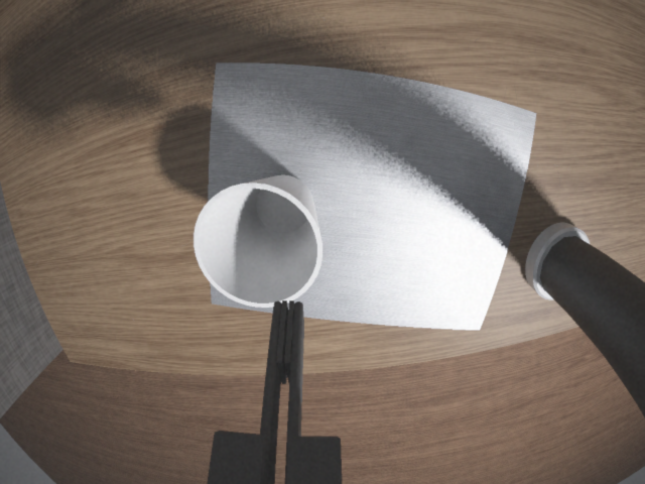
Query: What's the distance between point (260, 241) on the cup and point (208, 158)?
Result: 0.1 m.
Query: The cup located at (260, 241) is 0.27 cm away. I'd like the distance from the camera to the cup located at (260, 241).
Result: I think there's been a mix-up: it looks like 0.27 m, not 0.27 cm.
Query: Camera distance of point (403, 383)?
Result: 1.22 m.
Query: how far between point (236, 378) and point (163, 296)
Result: 1.07 m.
